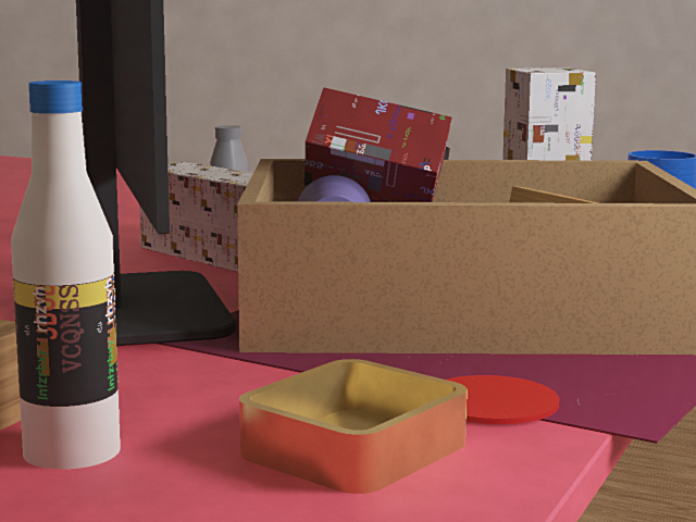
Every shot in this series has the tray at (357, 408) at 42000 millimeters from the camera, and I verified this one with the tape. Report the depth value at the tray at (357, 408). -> That 42000 millimeters doesn't fit this picture. I'd estimate 843 millimeters.
